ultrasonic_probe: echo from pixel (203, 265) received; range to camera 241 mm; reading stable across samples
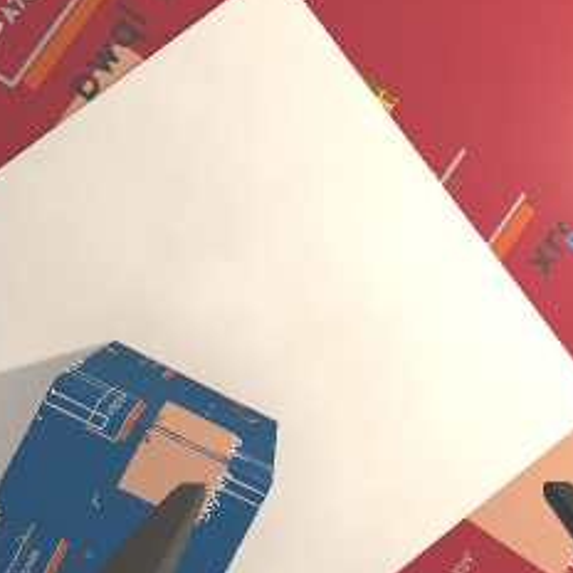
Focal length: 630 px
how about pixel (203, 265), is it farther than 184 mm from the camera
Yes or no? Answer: Yes.
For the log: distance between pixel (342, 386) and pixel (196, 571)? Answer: 84 mm.
